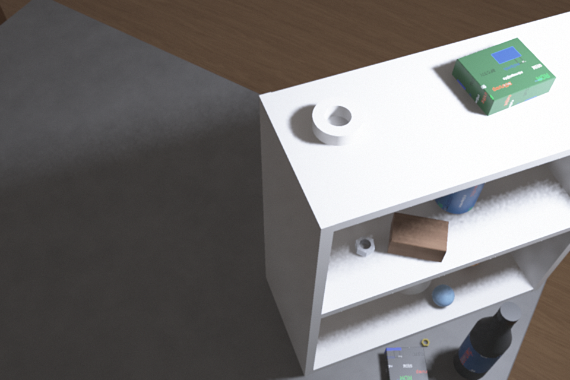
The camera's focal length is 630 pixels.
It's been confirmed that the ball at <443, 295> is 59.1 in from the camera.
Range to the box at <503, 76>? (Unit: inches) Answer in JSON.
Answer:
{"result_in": 39.9}
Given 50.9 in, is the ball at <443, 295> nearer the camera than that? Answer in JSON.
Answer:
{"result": false}
